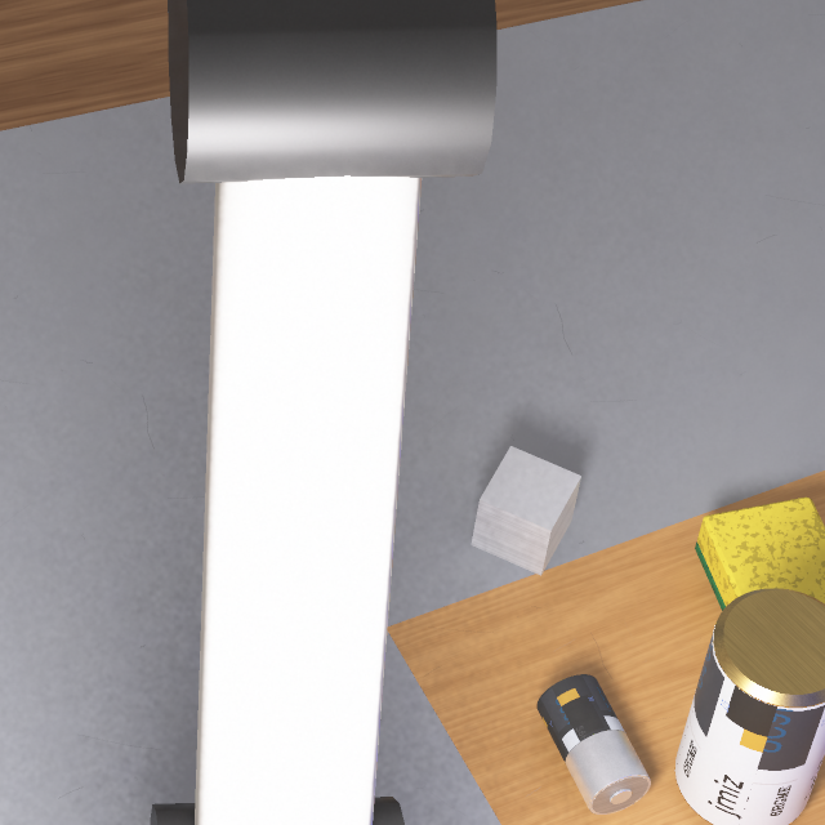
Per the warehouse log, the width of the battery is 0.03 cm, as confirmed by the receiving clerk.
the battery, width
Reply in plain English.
That 0.03 cm doesn't fit this picture. I'd estimate 0.03 m.

